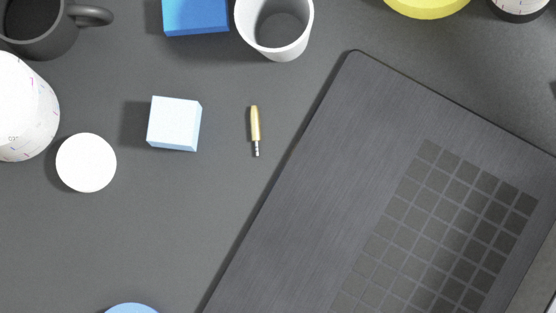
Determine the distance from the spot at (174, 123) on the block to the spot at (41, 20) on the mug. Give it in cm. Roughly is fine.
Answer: roughly 16 centimetres
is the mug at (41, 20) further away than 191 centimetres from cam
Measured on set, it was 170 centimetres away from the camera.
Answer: no
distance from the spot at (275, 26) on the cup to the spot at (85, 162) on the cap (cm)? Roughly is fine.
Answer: roughly 21 centimetres
